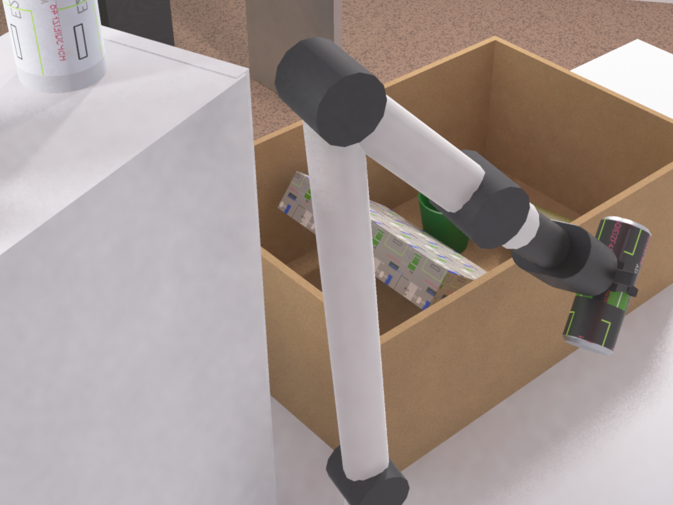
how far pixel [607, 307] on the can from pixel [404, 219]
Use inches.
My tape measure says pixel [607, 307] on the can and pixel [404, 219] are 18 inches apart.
You said it's 18 inches.

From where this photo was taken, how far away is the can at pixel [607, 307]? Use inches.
Depth: 36.9 inches.

